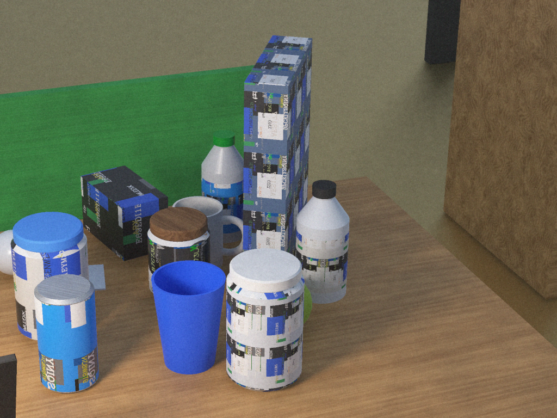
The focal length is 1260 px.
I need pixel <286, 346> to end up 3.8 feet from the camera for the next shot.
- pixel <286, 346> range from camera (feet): 4.6
